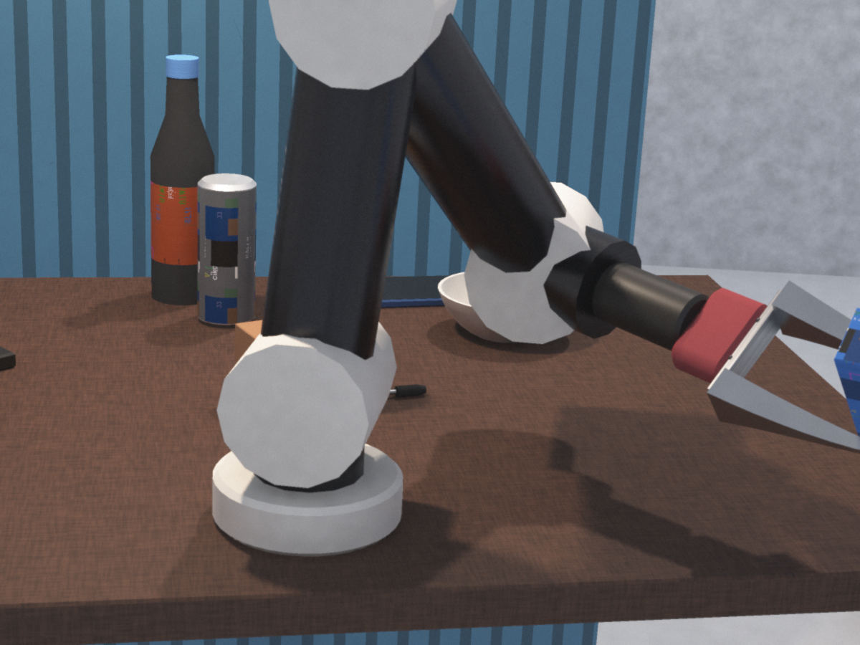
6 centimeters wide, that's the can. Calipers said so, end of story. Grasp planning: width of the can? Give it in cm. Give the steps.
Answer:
Real span = 6.0 cm (given)
There's nothing to calculate: the width is 6.0 cm.
